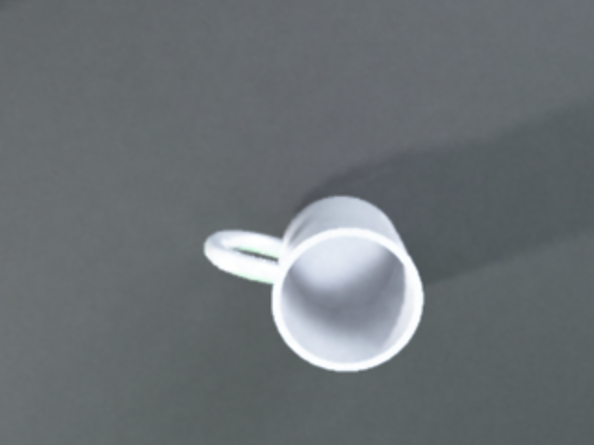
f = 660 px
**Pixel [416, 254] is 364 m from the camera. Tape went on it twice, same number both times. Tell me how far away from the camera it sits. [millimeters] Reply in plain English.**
Roughly 364mm. The 364 m figure must have the wrong number or unit.

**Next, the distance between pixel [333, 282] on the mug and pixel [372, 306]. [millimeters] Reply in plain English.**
Somewhere around 26mm.

